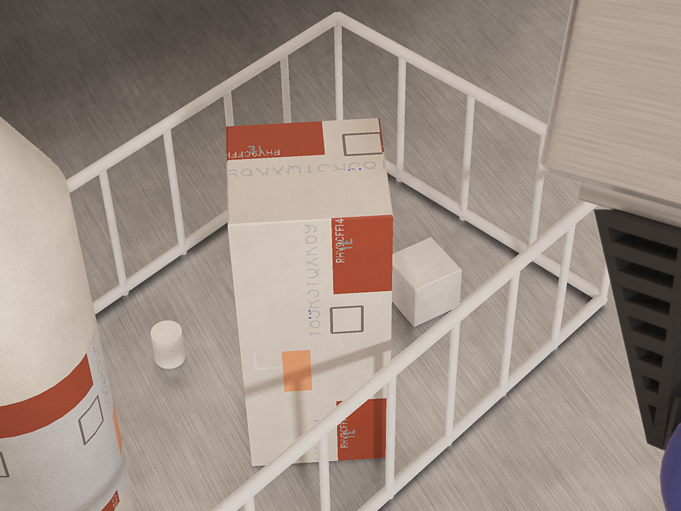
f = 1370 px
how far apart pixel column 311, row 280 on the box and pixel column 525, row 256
12.7 centimetres
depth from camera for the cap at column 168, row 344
79.4 centimetres
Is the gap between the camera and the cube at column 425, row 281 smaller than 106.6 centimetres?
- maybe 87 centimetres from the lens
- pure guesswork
yes
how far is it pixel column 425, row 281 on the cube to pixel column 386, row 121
19.2 centimetres
